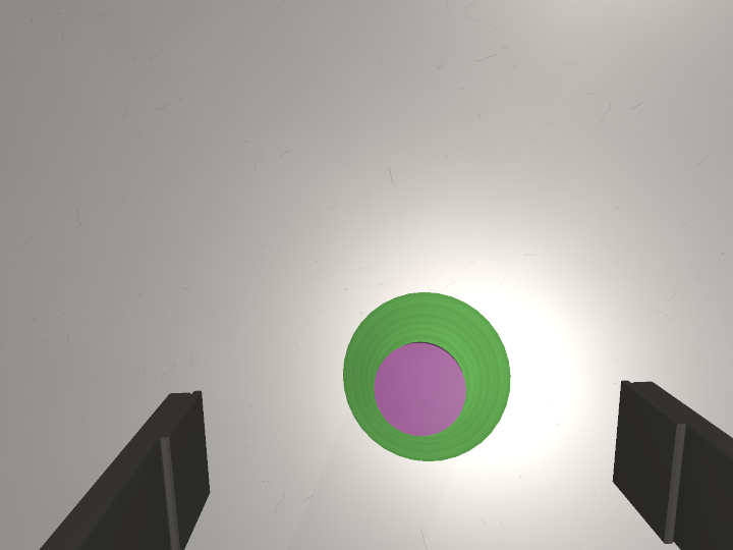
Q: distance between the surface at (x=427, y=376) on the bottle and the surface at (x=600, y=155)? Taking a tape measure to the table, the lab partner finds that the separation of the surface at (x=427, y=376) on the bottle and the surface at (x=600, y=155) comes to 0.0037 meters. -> Roughly 0.223 meters. The 0.0037 meters figure must have the wrong number or unit.
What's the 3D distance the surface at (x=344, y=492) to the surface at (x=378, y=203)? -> Roughly 0.185 meters.
